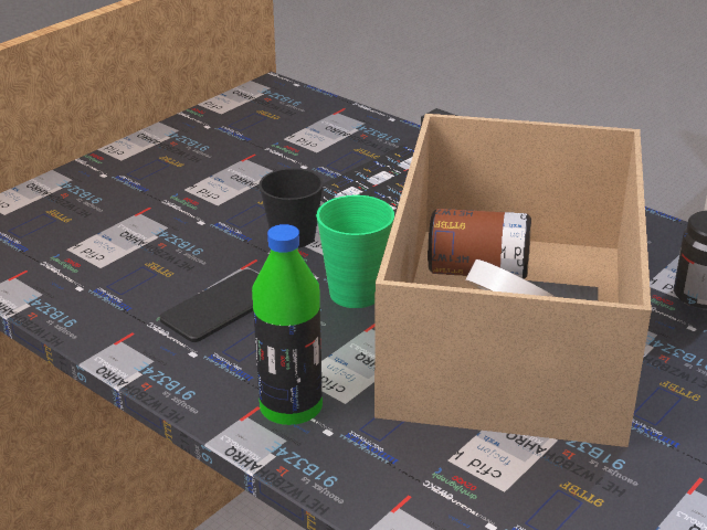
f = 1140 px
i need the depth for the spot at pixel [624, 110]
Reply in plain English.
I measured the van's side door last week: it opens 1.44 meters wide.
That's 3.82 meters.

